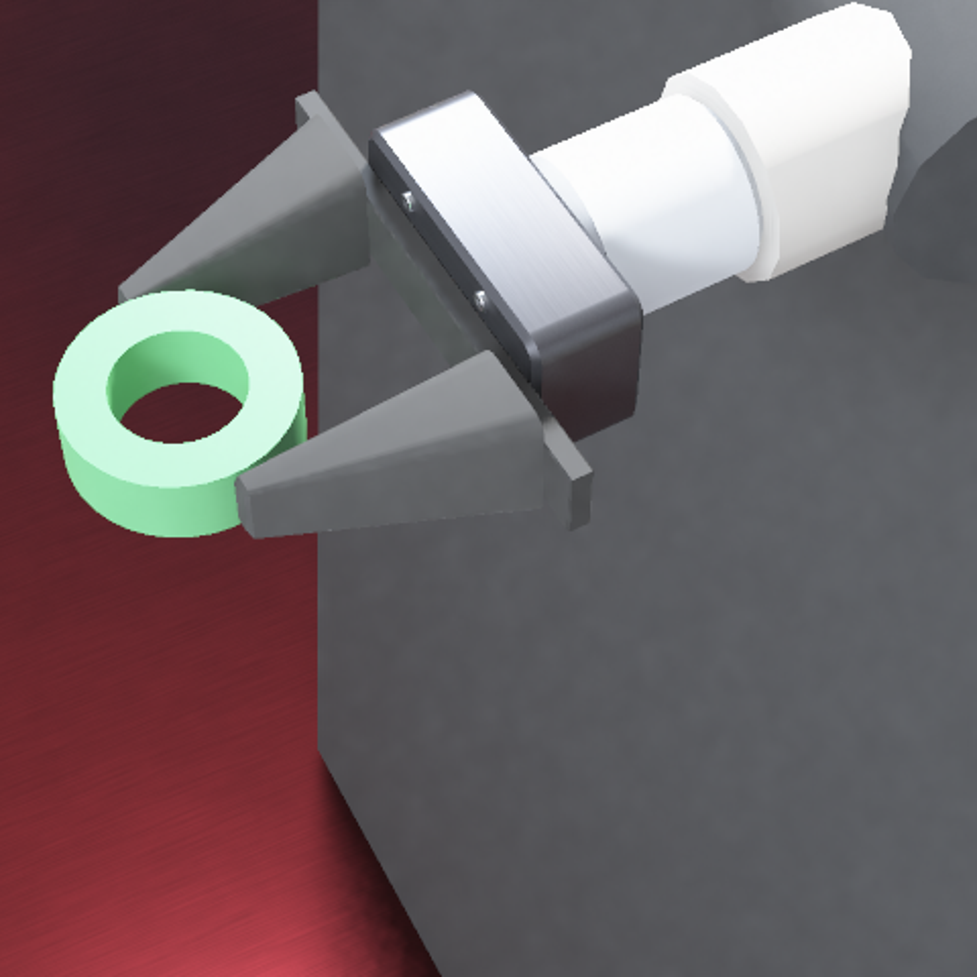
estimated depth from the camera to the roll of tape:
62 centimetres
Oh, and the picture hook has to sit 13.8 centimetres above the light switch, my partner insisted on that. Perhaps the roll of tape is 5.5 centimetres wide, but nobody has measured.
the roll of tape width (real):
5.4 centimetres
